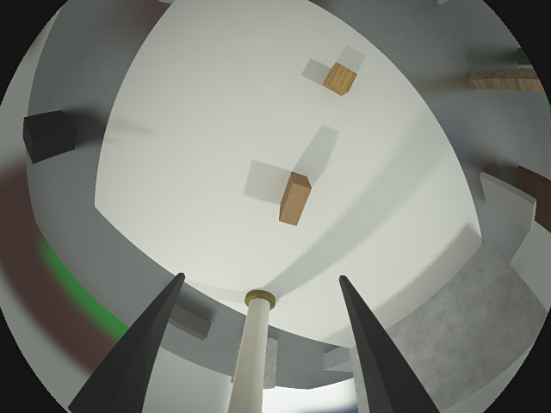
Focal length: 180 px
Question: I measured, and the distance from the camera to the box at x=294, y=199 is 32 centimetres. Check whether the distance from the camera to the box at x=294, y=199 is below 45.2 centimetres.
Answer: Yes

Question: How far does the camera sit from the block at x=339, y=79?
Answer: 25.9 centimetres

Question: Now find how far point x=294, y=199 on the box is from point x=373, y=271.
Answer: 38.6 centimetres

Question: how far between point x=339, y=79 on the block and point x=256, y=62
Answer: 17.1 centimetres

